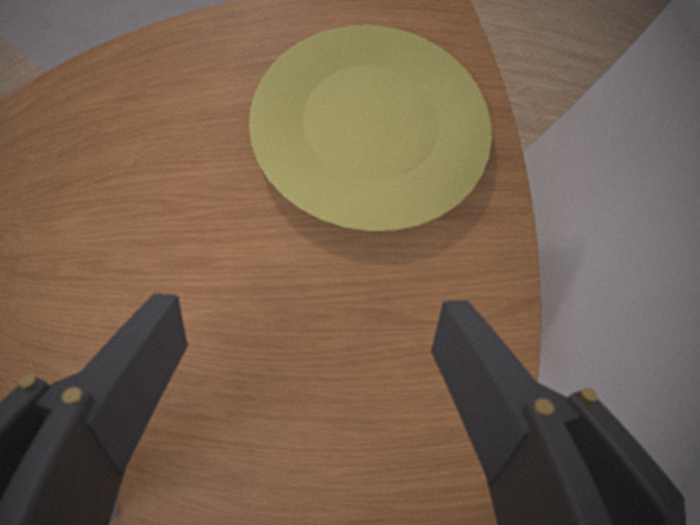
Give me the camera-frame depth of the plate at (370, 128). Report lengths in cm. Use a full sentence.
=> Measured from the camera, the plate at (370, 128) is 28 cm away.
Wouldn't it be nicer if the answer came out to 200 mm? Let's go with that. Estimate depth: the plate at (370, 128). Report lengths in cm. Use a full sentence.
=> The camera sees the plate at (370, 128) at a depth of 28 cm.
